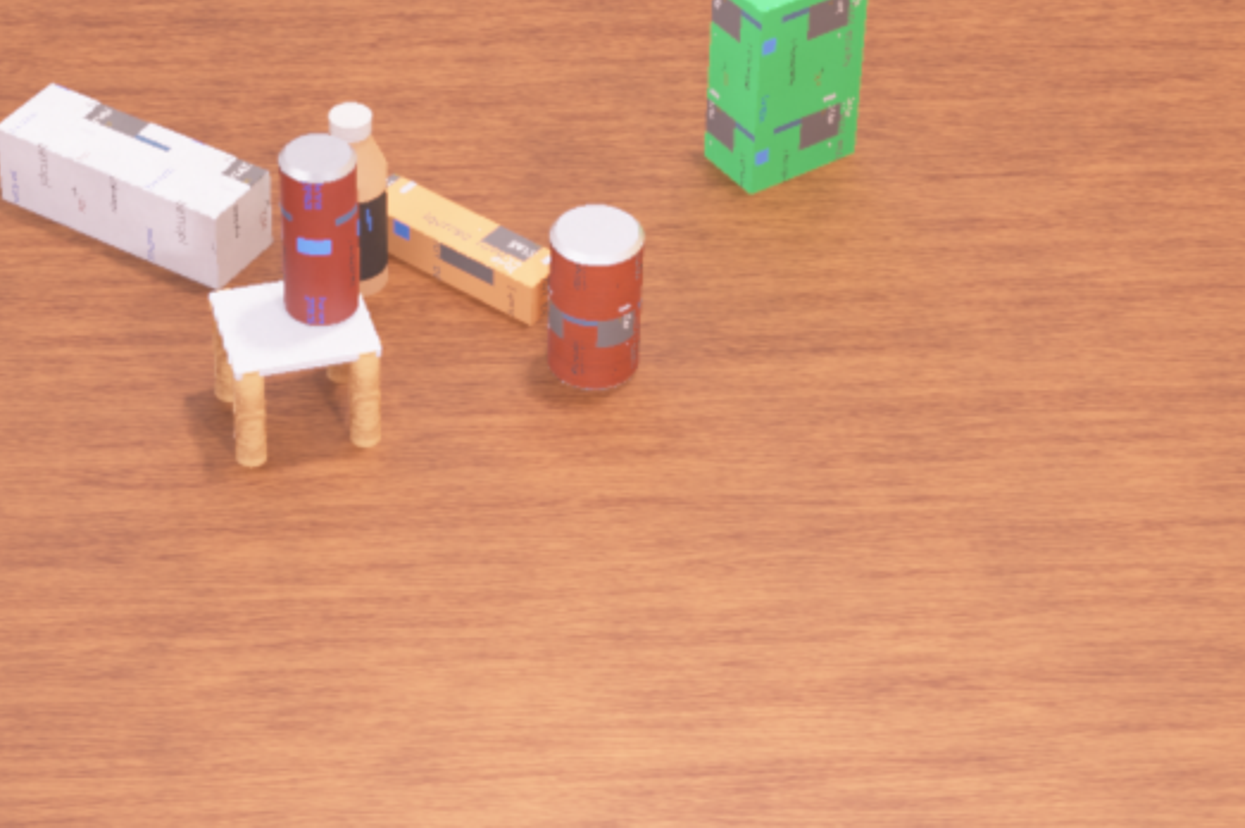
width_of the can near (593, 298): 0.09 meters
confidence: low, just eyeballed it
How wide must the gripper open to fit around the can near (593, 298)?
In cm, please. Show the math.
Distance from the camera ≈ 239.6 cm
Opposite edges: (548, 295), (641, 299)
Apparent span = √((641 - 548)² + (299 - 295)²) = 93 px
Focal length ≈ 3410 px
Physical span = distance from the camera · apparent span / focal length = 239.6 · 93 / 3410 = 6.5 cm
